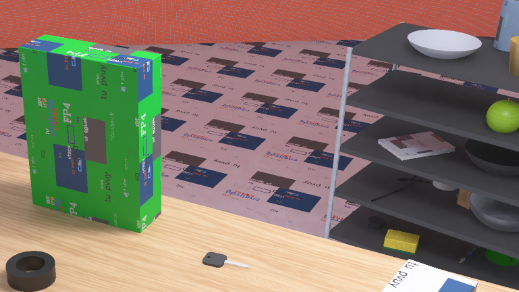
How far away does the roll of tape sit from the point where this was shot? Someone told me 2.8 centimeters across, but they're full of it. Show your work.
Real span: about 5.3 cm
Endpoints: (6, 271), (55, 271)
Span in the image = 55 - 6 = 49 px
Focal length: about 790 px
Distance = focal length * real span / span in the image = 790 * 5.3 / 49 = 85.4 cm
